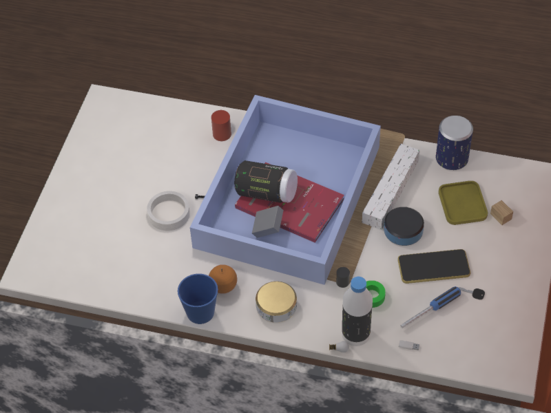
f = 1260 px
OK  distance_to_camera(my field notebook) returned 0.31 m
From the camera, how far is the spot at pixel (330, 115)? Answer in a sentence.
The camera sees the spot at pixel (330, 115) at a depth of 2.84 m.
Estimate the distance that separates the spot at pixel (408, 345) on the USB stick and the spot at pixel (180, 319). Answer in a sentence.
In the real scene, the spot at pixel (408, 345) on the USB stick and the spot at pixel (180, 319) are separated by 0.47 m, point to point.
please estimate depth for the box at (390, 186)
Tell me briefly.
The scene depth at the box at (390, 186) is 2.76 m.
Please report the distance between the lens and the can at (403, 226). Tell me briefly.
The depth of the can at (403, 226) is 2.69 m.
